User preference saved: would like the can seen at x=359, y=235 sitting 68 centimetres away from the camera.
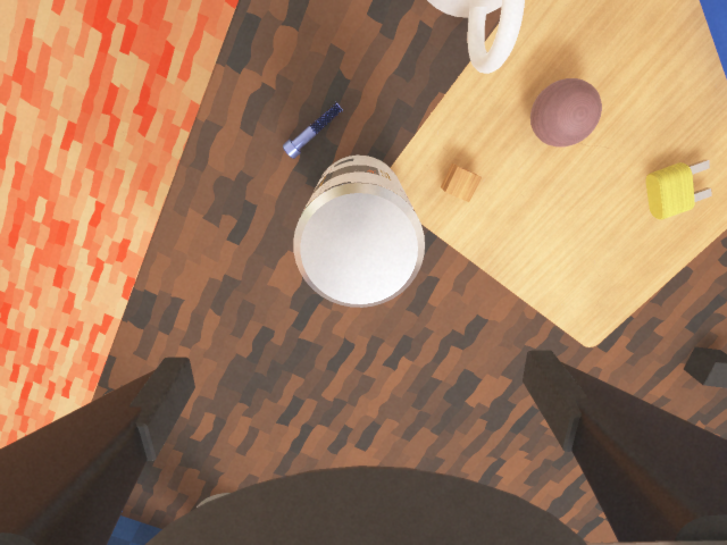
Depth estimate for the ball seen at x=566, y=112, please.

25.4 centimetres from the camera.

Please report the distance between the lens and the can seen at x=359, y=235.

I'd say 19.9 centimetres.

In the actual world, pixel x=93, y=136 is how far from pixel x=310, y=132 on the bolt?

It's about 89.9 centimetres.

